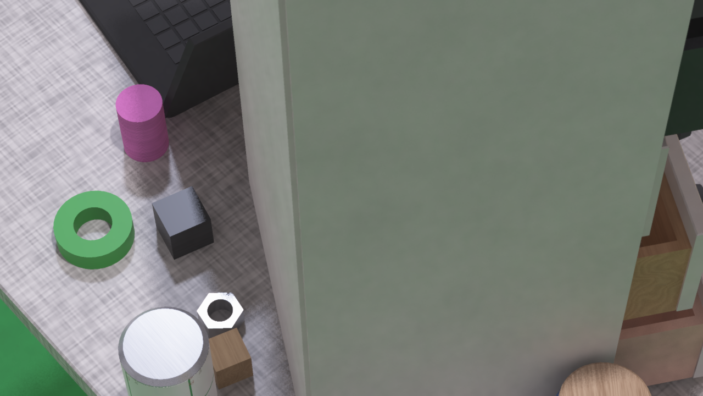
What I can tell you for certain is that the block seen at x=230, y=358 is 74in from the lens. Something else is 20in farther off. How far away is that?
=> It works out to 94in.
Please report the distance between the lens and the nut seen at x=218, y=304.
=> That's 76.6in.
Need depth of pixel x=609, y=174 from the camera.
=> The depth is 59.1in.
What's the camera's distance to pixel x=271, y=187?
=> It's 65.7in away.
